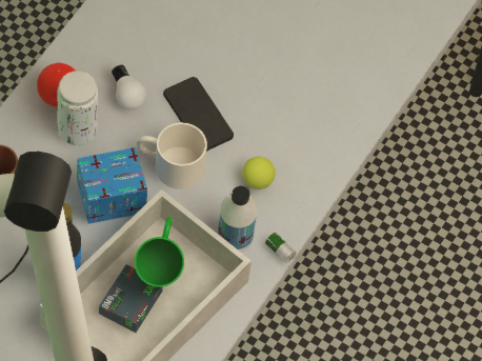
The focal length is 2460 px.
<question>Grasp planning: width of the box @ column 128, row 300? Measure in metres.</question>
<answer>approximately 0.08 meters</answer>
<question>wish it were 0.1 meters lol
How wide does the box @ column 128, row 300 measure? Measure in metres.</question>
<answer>approximately 0.08 meters</answer>
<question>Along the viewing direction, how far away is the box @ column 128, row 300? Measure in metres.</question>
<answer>approximately 4.1 meters</answer>
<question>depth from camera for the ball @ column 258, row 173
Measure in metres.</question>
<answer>approximately 4.2 meters</answer>
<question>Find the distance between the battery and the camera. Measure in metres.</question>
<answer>approximately 4.16 meters</answer>
